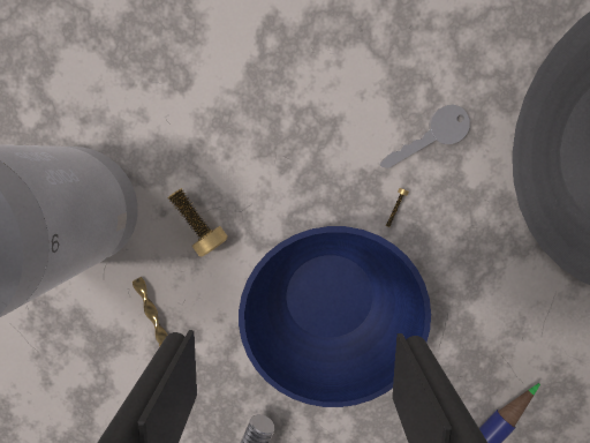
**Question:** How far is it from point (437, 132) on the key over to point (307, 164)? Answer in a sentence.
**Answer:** The segment joining point (437, 132) on the key and point (307, 164) has a length of 72 mm.

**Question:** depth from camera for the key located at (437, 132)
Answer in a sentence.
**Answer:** The key located at (437, 132) is at a depth of 212 mm.

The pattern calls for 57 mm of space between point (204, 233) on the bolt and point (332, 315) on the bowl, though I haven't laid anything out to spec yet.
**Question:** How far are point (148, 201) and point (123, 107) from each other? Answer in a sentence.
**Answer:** Measured in 3D, the distance from point (148, 201) to point (123, 107) is 52 mm.

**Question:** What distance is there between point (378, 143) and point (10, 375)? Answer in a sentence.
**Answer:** Measured point to point, point (378, 143) and point (10, 375) are 263 mm apart.

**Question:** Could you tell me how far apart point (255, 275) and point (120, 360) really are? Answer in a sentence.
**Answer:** As the crow flies, point (255, 275) to point (120, 360) is 116 mm.

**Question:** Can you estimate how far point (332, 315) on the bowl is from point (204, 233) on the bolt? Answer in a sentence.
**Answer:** A string stretched from point (204, 233) on the bolt to point (332, 315) on the bowl would measure 88 mm.

